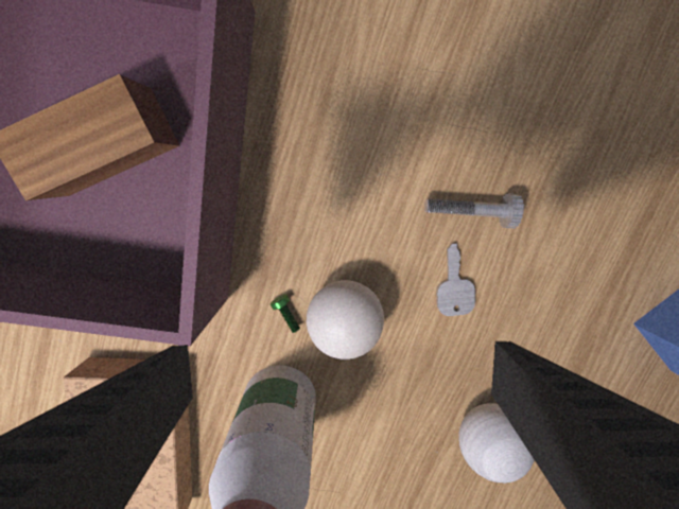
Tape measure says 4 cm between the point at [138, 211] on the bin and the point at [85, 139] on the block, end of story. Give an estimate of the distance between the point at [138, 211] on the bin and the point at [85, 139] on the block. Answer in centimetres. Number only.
4
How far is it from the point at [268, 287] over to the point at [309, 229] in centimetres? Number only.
3.5
